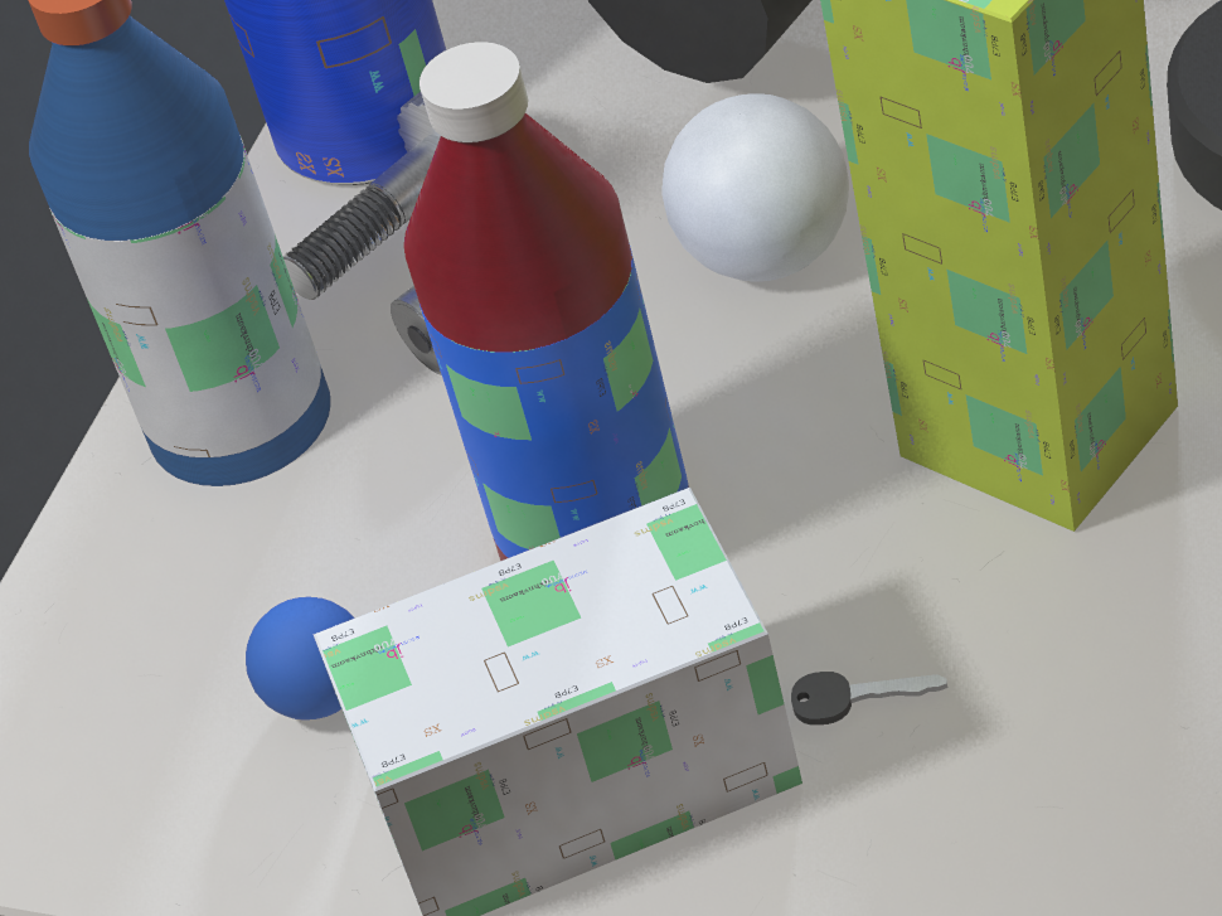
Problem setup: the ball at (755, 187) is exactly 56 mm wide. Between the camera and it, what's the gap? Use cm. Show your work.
Real span ≈ 5.6 cm (given)
Edges: (689, 121), (821, 253)
Span in the image = sqrt((821 - 689)^2 + (253 - 121)^2) = 187 px
Focal length ≈ 3270 px
Depth = focal length * real span / span in the image = 3270 * 5.6 / 187 = 97.9 cm
